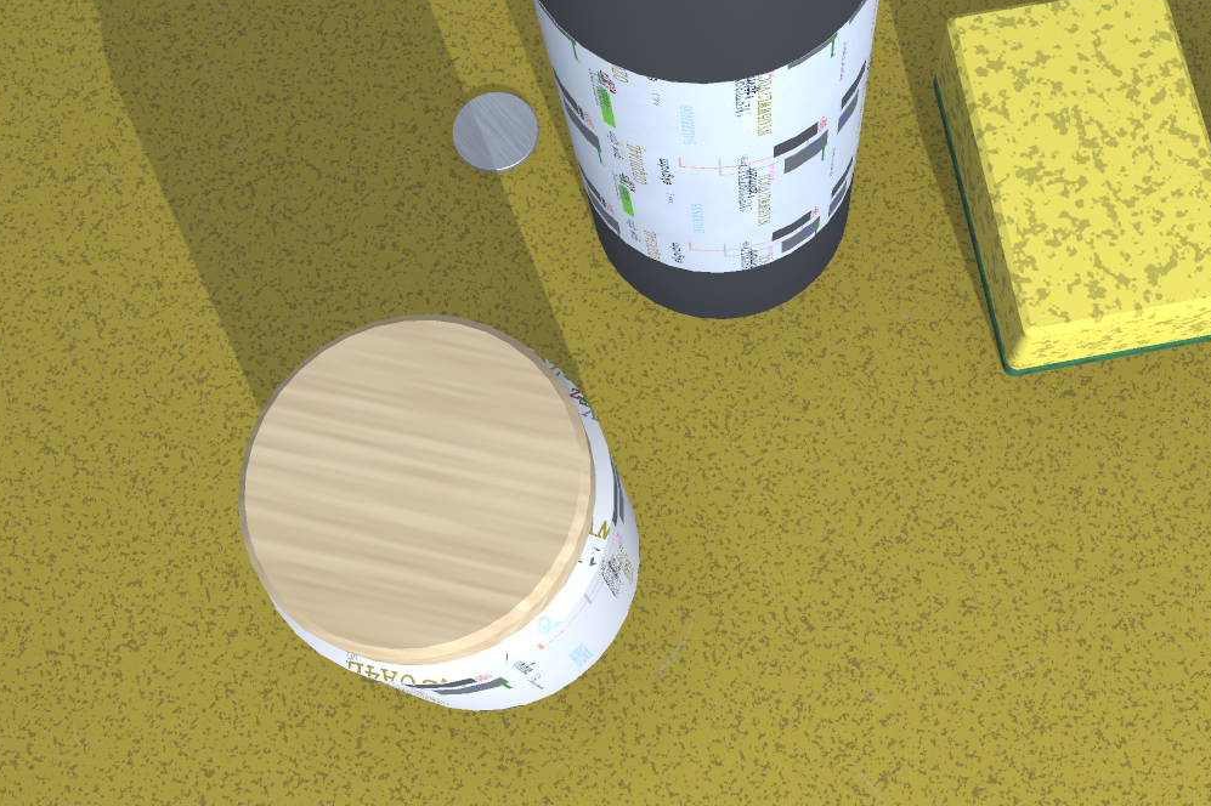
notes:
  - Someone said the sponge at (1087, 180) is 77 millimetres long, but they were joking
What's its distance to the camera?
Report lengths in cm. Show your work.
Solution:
Physical size ≈ 10.2 cm
Edges: (1047, 0), (1134, 353)
Apparent size = √((1134 − 1047)² + (353 − 0)²) = 364 px
Focal length ≈ 1570 px
Depth = focal length × physical size / apparent size = 1570 × 10.2 / 364 = 44.0 cm
